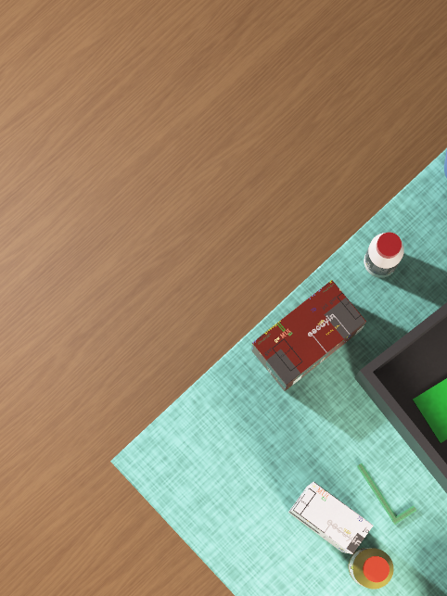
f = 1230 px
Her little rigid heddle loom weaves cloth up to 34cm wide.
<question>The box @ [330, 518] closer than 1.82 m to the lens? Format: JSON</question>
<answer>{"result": true}</answer>
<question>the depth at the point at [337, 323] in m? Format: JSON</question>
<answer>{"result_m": 1.51}</answer>
